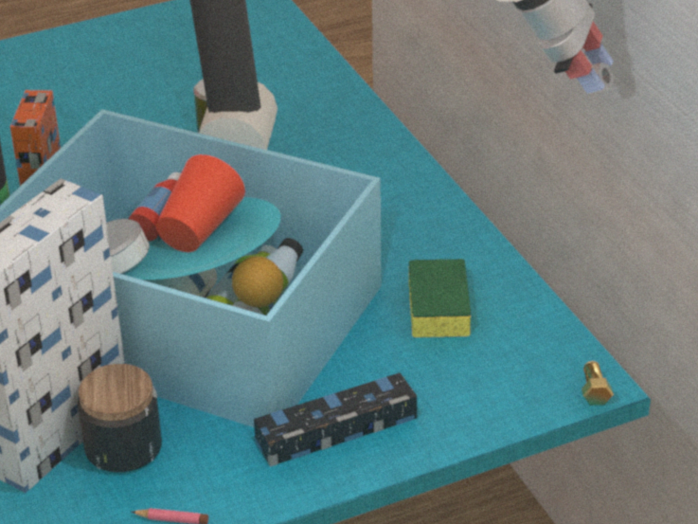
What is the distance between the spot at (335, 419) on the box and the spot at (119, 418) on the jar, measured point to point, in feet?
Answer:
I get 0.8 feet.
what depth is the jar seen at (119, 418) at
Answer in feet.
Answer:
It's about 6 feet away.
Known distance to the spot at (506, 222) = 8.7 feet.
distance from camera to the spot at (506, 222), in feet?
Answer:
Depth: 8.7 feet.
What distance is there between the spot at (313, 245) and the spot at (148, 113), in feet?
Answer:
I get 1.5 feet.
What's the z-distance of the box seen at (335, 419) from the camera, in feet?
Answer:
The camera is 6.1 feet from the box seen at (335, 419).
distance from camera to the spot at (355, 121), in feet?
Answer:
The depth is 8 feet.
